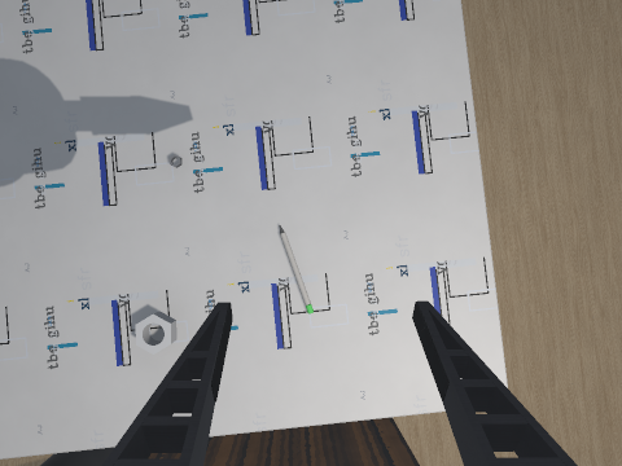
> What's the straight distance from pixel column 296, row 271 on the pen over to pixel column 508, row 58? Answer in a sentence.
The straight-line distance between pixel column 296, row 271 on the pen and pixel column 508, row 58 is 119.7 cm.
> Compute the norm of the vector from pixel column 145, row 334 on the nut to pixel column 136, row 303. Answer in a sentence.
A string stretched from pixel column 145, row 334 on the nut to pixel column 136, row 303 would measure 3.8 cm.
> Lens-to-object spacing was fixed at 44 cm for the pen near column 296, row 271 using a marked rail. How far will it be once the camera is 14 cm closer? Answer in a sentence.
Going by the figure you gave, it's 30 cm.
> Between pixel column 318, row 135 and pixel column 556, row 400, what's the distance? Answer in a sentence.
A string stretched from pixel column 318, row 135 to pixel column 556, row 400 would measure 124.7 cm.
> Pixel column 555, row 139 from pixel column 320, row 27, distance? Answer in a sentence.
As the crow flies, pixel column 555, row 139 to pixel column 320, row 27 is 110.2 cm.
